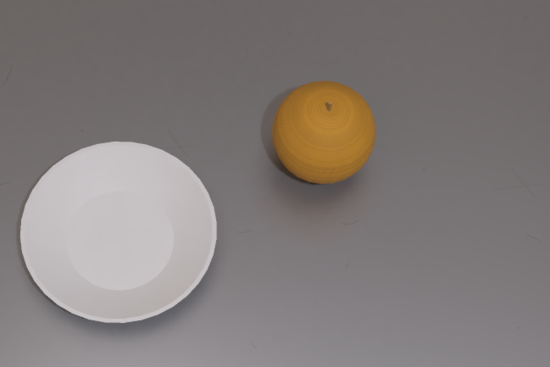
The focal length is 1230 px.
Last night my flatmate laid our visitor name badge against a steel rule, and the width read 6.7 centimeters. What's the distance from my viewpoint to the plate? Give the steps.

Physical size ≈ 14.1 cm
Opposite edges: (20, 232), (216, 232)
Apparent size = 216 - 20 = 196 px
Distance = focal length · physical size / apparent size = 1230 · 14.1 / 196 = 88.5 cm
